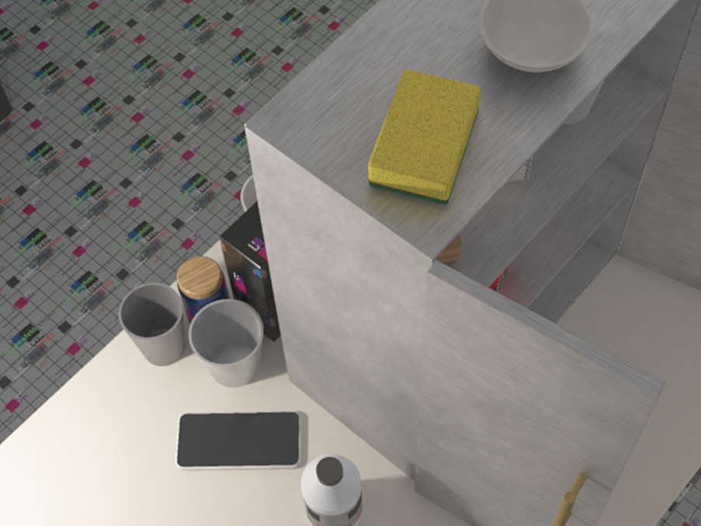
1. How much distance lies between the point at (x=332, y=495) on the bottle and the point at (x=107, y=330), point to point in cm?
~136.3 cm.
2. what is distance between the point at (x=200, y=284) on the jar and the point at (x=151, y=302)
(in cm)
~8 cm.
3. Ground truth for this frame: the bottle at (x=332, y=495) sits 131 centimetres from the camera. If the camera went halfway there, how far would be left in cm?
65.5 cm.
